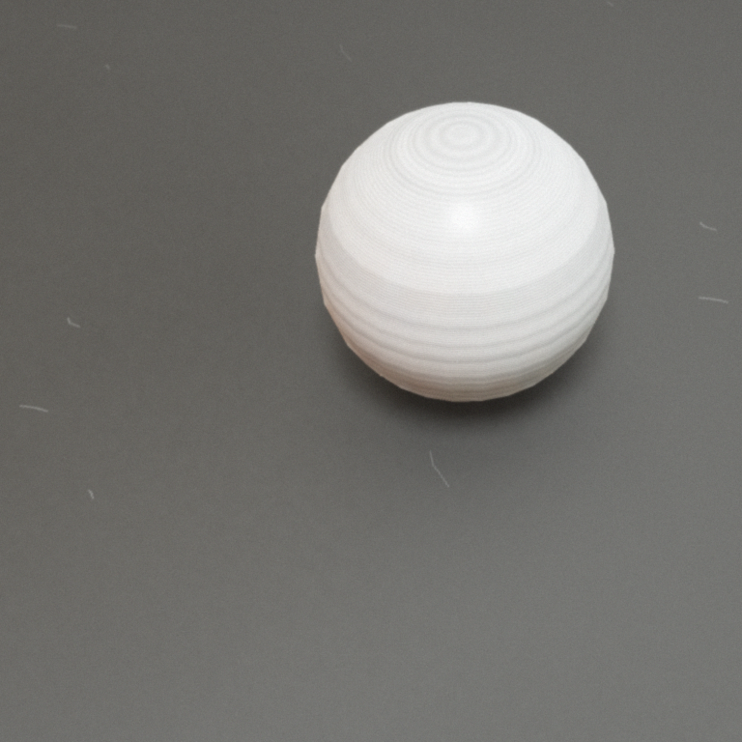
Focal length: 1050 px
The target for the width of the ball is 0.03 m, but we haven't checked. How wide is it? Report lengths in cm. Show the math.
Distance ~ 22.3 cm
Endpoints: (319, 281), (608, 223)
Apparent span = sqrt((608 - 319)**2 + (281 - 223)**2) = 295 px
True span = distance * apparent span / focal length = 22.3 * 295 / 1050 = 6.3 cm
